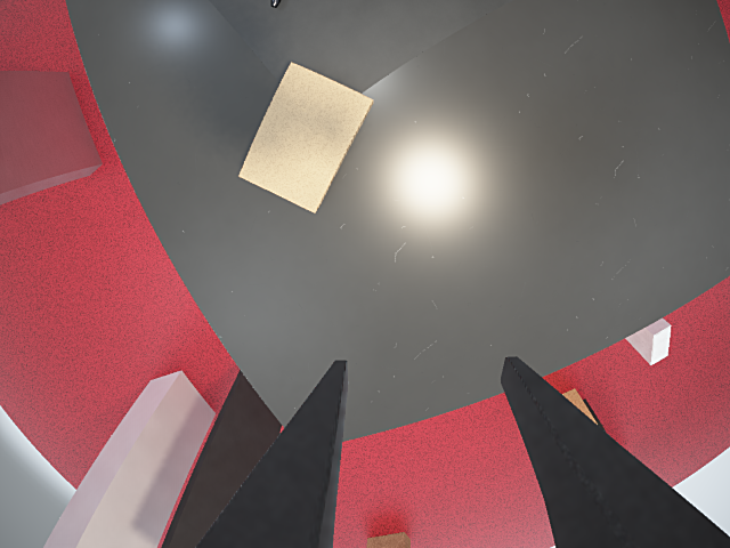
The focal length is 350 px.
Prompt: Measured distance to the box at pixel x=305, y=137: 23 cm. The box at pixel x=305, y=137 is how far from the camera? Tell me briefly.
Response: Depth: 23 cm.

